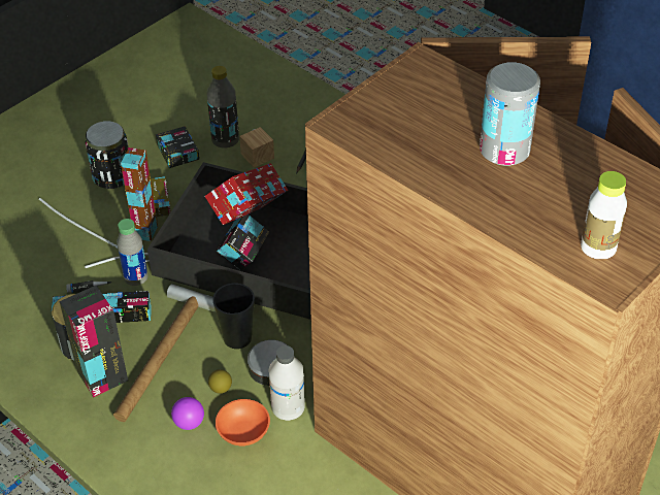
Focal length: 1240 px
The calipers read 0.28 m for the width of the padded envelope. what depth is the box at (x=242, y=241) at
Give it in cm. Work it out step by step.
Physical size ~ 7.0 cm
Edges: (227, 232), (258, 250)
Size in pixels = sqrt((258 - 227)**2 + (250 - 232)**2) = 36 px
Depth = focal length * physical size / size in pixels = 1240 * 7.0 / 36 = 241.1 cm
